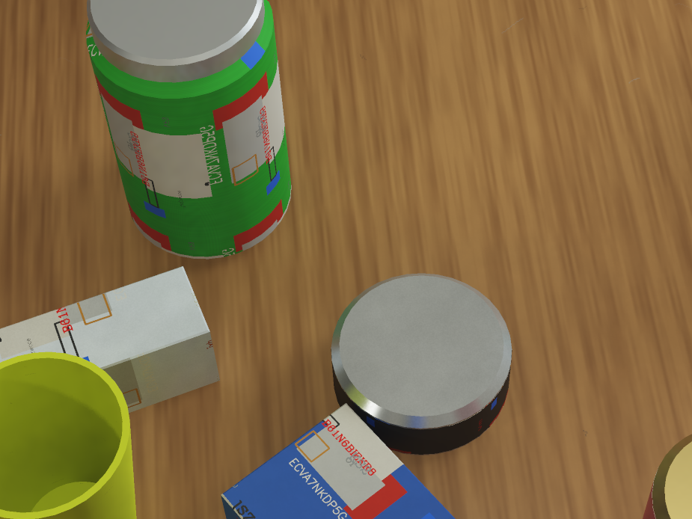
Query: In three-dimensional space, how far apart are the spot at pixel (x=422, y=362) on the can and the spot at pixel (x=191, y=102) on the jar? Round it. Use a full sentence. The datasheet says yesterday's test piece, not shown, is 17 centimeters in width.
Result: The distance from the spot at pixel (x=422, y=362) on the can to the spot at pixel (x=191, y=102) on the jar is 16 centimeters.
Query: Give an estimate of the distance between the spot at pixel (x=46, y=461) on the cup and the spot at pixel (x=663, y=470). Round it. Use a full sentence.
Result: Taking depth into account, the spot at pixel (x=46, y=461) on the cup and the spot at pixel (x=663, y=470) are 28 centimeters apart.
